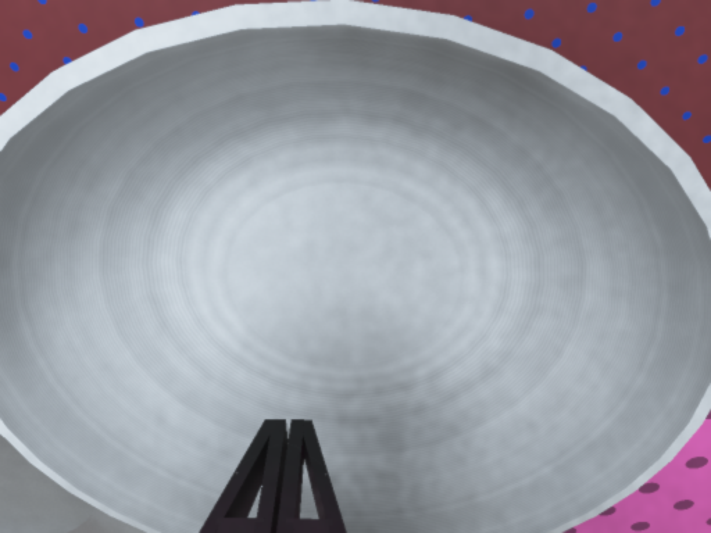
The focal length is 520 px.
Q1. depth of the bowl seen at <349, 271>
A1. Depth: 150mm.

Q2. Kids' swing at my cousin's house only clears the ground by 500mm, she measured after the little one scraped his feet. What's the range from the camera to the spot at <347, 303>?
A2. Its depth is about 157mm.

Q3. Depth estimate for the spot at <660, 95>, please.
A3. 122mm or so.

